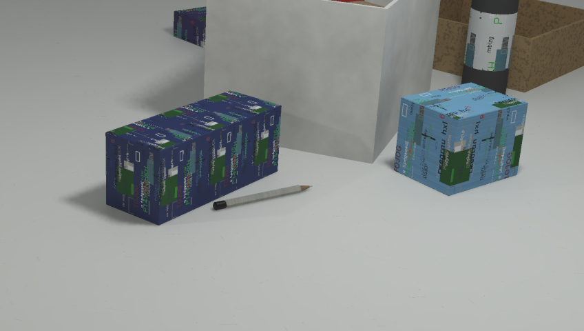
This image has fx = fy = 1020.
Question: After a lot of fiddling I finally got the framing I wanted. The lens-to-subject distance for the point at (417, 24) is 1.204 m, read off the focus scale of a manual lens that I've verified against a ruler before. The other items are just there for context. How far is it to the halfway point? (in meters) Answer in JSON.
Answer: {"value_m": 0.602}

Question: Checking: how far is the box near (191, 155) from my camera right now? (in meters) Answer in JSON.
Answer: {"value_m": 0.936}

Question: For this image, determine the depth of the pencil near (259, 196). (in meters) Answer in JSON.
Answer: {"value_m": 0.985}

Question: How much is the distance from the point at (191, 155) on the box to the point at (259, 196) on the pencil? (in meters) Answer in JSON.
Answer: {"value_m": 0.088}

